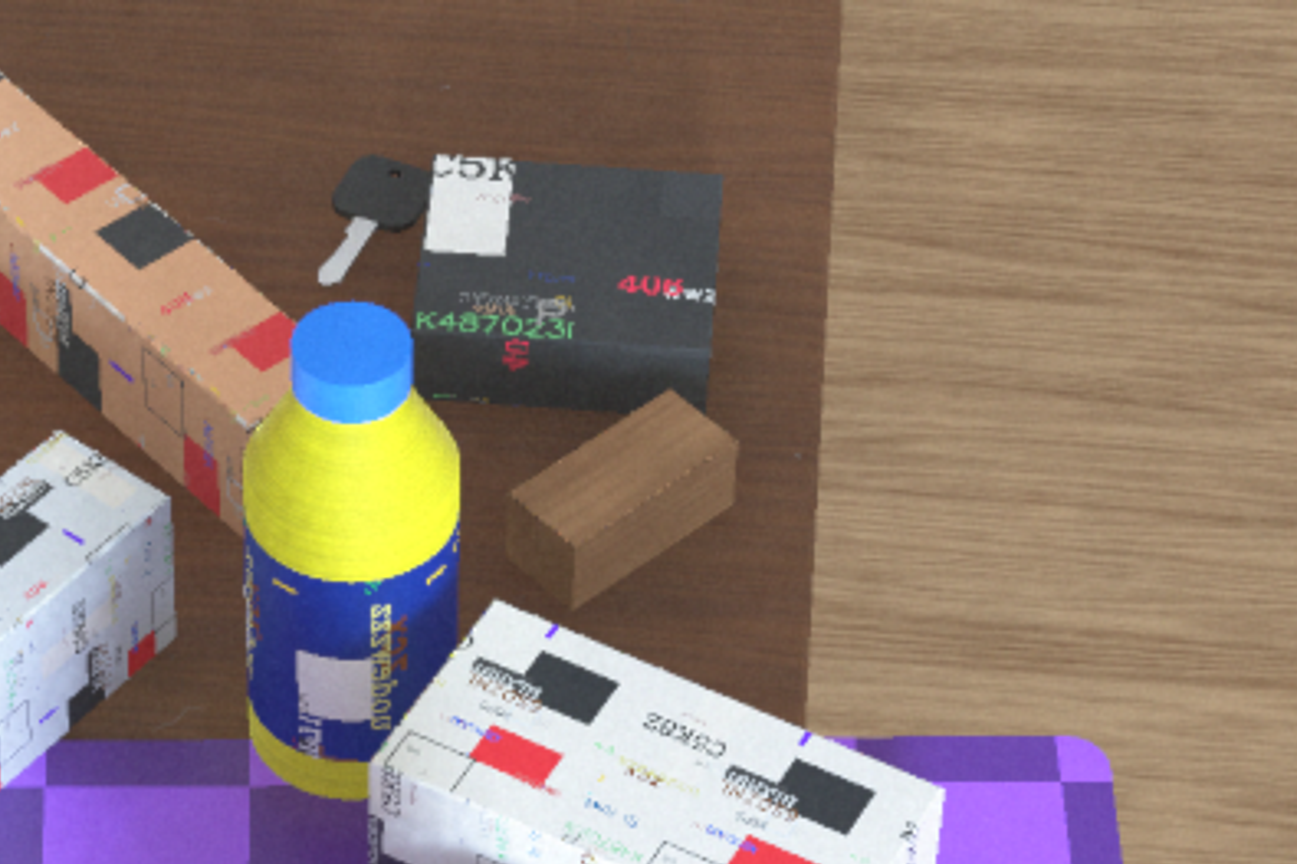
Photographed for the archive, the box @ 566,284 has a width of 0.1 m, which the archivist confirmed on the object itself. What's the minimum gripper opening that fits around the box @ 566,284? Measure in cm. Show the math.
True size: about 10.0 cm, as given
So the width is 10.0 cm.
